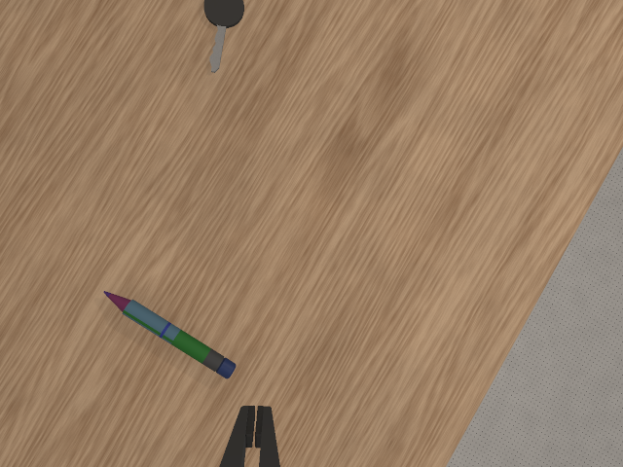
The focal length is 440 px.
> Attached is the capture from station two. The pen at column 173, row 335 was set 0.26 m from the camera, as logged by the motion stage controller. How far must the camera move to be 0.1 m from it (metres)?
0.16 m
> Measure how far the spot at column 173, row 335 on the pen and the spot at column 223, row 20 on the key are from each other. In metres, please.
0.2 m
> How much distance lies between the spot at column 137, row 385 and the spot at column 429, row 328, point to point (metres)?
0.19 m
